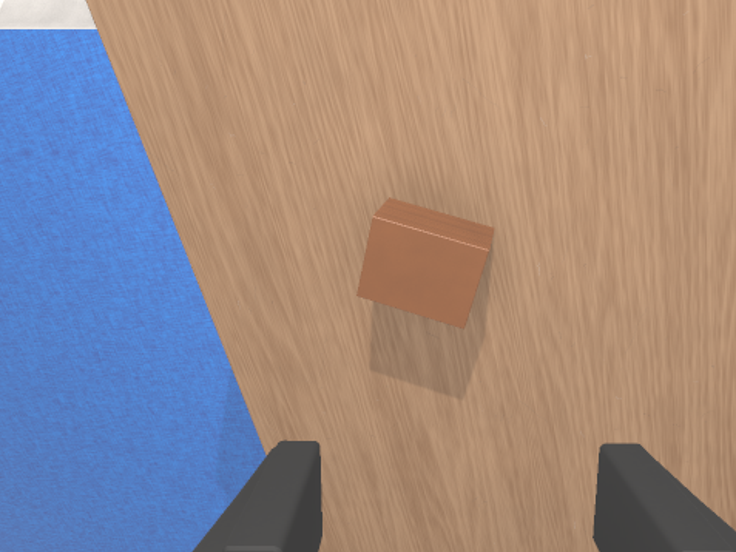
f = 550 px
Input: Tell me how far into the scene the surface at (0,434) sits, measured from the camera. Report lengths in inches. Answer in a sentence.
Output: The z-distance from the camera to the surface at (0,434) is 65.8 in.
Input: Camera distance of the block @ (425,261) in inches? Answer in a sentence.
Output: The z-distance from the camera to the block @ (425,261) is 13.5 in.
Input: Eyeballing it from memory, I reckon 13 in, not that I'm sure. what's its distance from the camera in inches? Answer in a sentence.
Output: Seen from the camera, the block @ (425,261) lies at a depth of 13.5 in.
